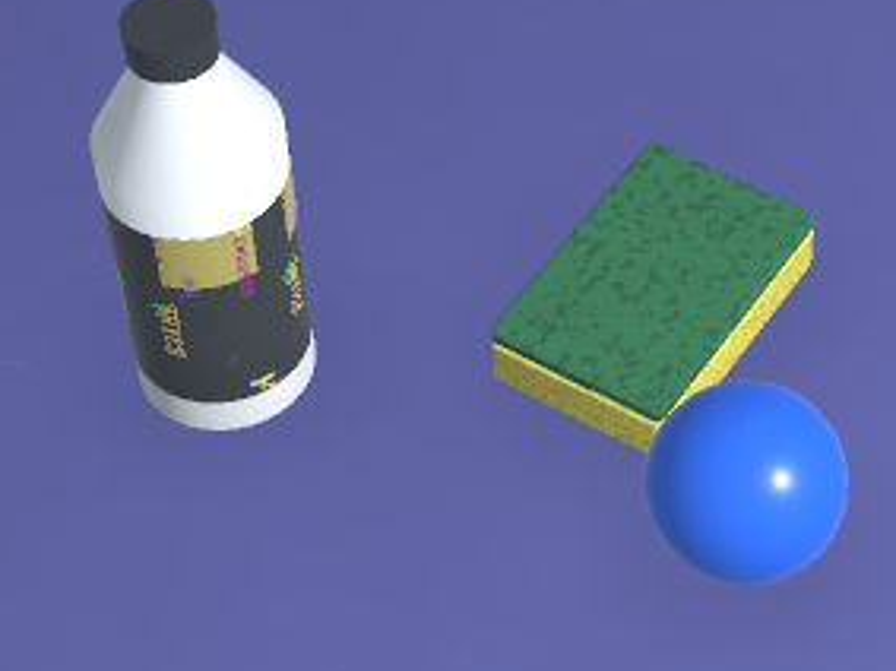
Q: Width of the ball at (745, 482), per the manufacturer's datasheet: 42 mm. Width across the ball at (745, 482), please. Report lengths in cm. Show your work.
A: Actual size = 4.2 cm (given)
No estimate is needed, so the answer is 4.2 cm.
